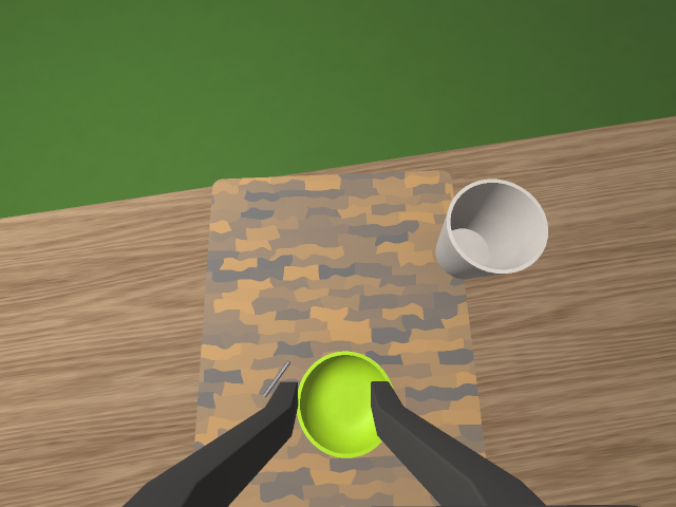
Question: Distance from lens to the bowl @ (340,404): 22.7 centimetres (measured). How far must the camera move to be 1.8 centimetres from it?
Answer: 20.9 centimetres

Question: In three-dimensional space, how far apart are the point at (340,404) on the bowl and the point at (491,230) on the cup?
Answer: roughly 15.3 centimetres

